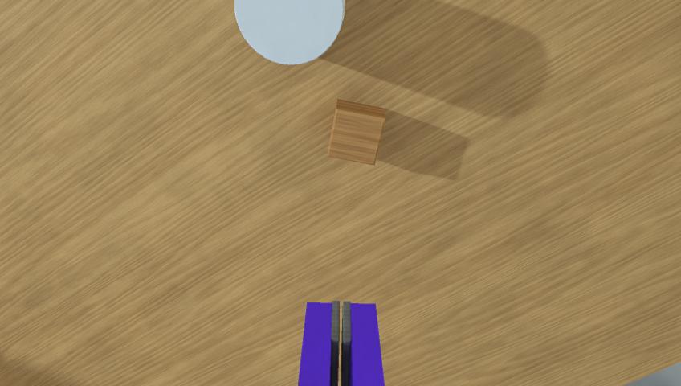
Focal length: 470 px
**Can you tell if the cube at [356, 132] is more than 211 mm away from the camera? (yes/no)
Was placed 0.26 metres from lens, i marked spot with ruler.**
yes

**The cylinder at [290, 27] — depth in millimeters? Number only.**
210

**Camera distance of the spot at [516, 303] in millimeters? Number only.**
337

